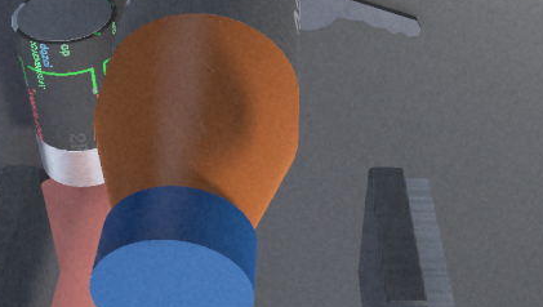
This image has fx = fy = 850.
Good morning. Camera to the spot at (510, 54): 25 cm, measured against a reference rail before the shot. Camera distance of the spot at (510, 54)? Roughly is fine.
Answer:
25 cm.
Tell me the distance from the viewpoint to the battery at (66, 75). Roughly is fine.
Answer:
22 cm.
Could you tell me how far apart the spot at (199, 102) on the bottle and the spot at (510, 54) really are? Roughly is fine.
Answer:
14 cm.
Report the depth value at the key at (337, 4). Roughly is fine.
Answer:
24 cm.
